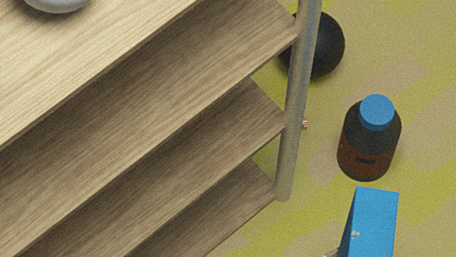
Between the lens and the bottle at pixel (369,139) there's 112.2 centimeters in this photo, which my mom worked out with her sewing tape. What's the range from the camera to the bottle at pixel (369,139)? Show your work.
Distance ~ 112.2 cm (your figure)
There's nothing to calculate: the depth is 112.2 cm.
